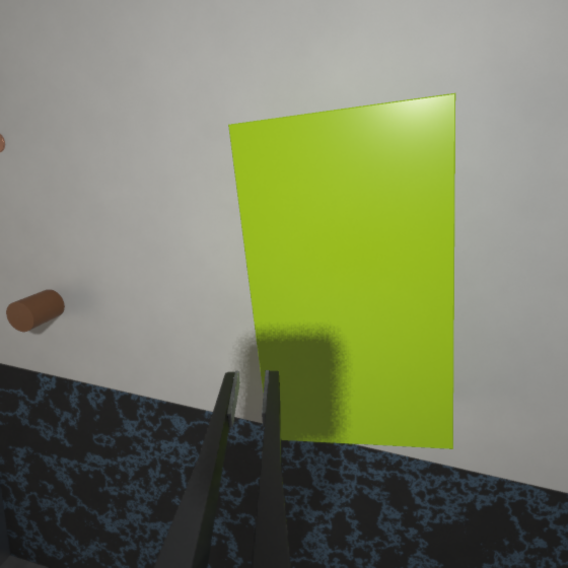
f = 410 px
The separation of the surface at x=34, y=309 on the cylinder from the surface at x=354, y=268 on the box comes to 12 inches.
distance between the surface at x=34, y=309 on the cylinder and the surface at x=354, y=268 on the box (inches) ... 12
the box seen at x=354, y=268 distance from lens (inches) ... 11
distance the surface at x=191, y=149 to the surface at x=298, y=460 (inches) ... 43.5
